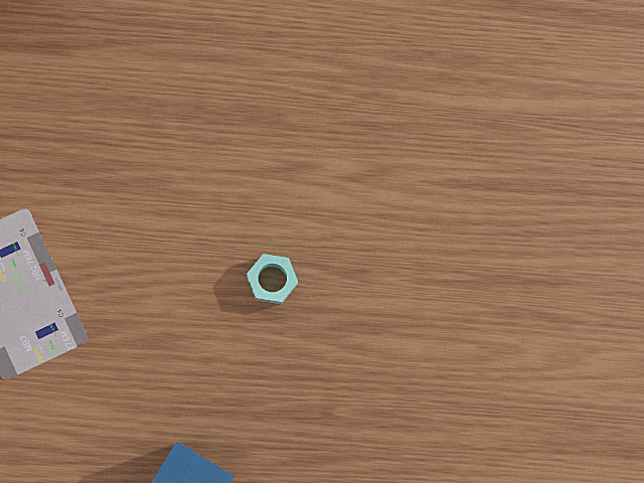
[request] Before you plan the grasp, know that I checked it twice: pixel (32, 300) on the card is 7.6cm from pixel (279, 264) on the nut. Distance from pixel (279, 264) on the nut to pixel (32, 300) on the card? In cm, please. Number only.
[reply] 7.6
